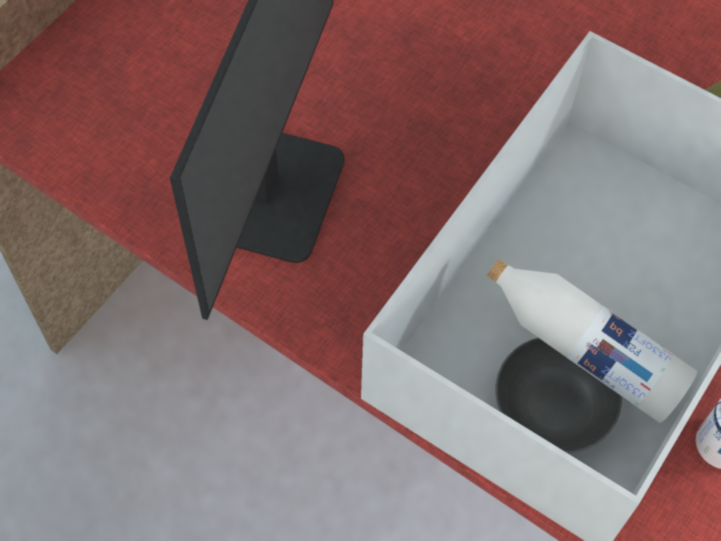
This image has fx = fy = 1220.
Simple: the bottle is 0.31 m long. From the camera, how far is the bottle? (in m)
1.66 m.
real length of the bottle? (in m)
0.31 m.
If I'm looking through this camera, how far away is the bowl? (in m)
1.77 m.
